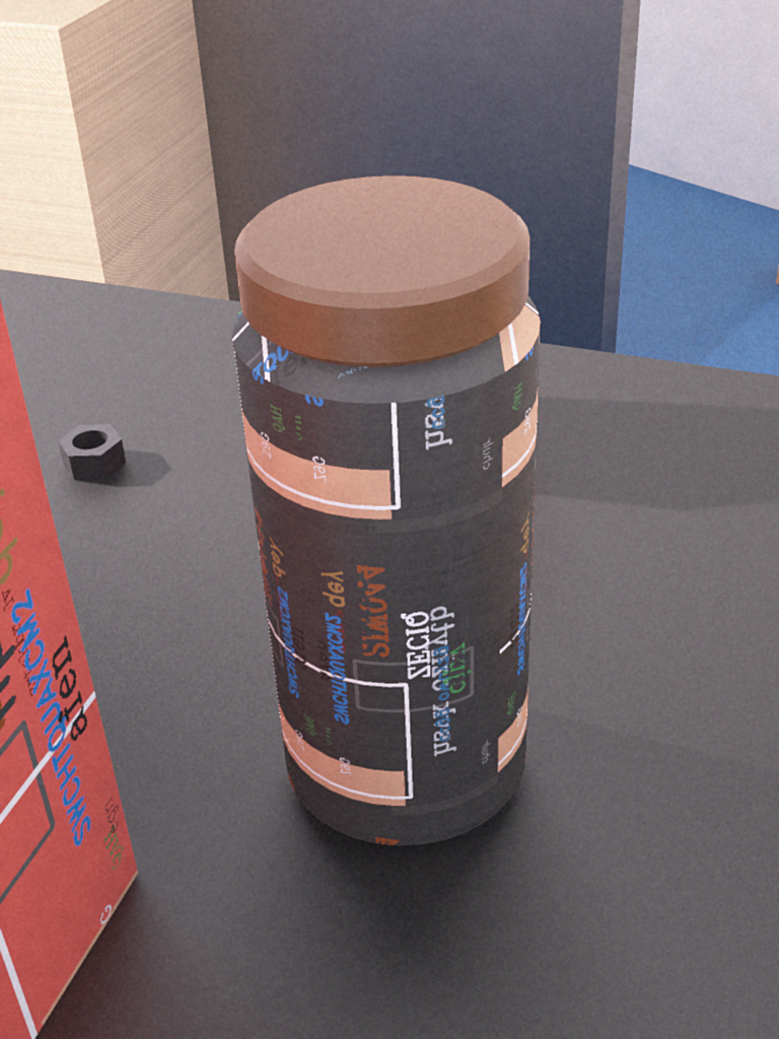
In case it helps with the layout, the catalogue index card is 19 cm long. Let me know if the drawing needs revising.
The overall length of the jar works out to 15.3 cm.
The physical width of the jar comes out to 5.9 cm.
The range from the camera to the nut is 44.9 cm.
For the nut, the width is 2 cm.
